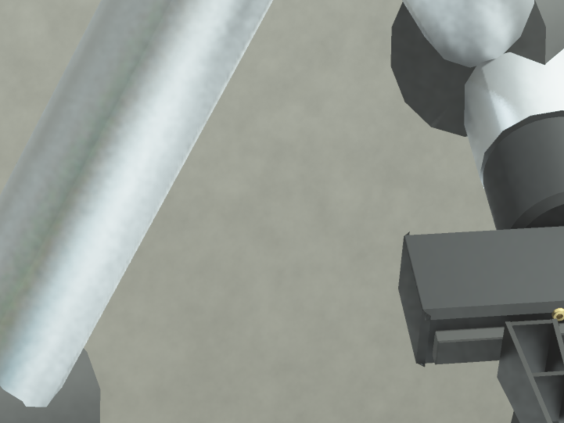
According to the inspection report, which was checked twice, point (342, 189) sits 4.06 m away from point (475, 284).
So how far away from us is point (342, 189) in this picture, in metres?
around 5.2 m

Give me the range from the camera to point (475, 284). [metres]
around 1.14 m

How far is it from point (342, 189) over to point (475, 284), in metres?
4.06 m

